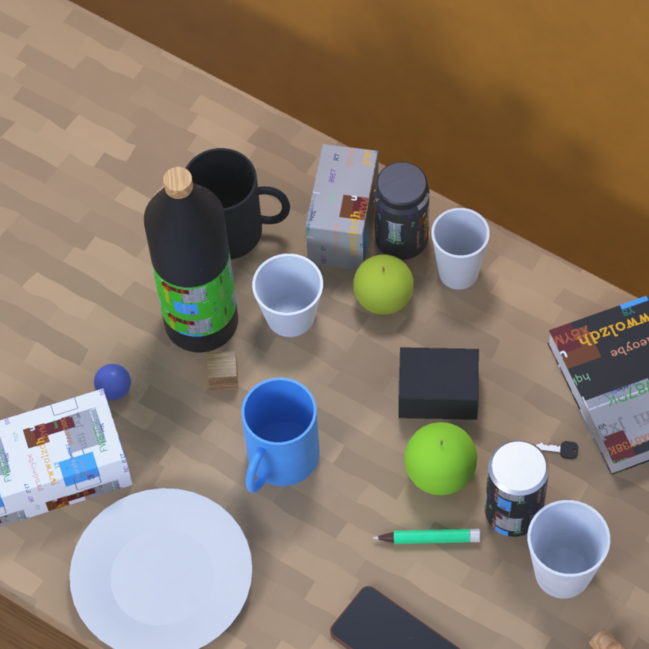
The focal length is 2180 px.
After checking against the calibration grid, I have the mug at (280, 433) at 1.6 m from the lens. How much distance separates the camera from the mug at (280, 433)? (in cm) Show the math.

Distance ≈ 160.0 cm (given)
Answer: 160.0 cm
